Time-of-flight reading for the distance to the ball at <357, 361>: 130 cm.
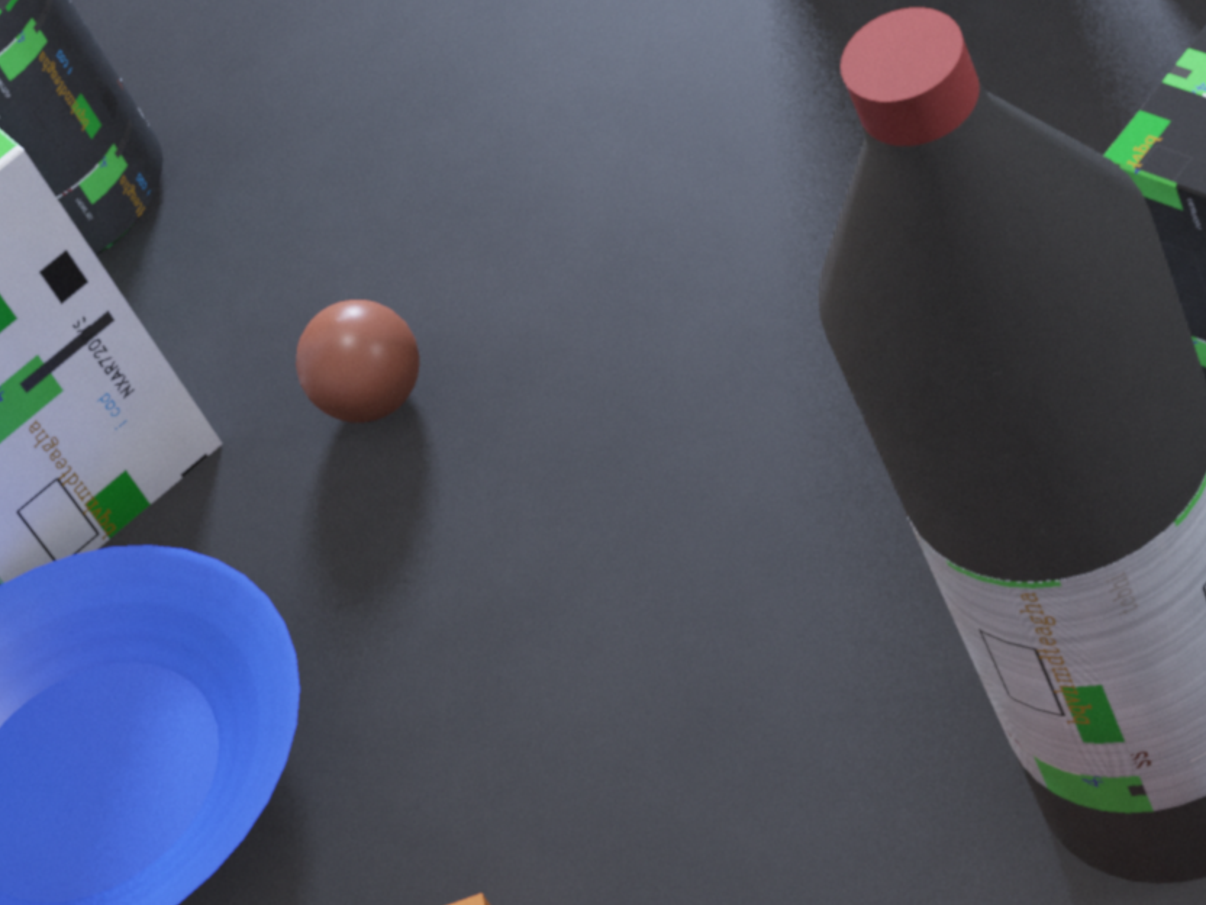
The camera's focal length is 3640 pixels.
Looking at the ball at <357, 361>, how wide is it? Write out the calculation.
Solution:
Distance = 130.0 cm, as given
Edges: (303, 334), (411, 388)
Span in pixels = sqrt((411 - 303)^2 + (388 - 334)^2) = 121 px
Physical span = distance * span in pixels / focal length = 130.0 * 121 / 3640 = 4.3 cm
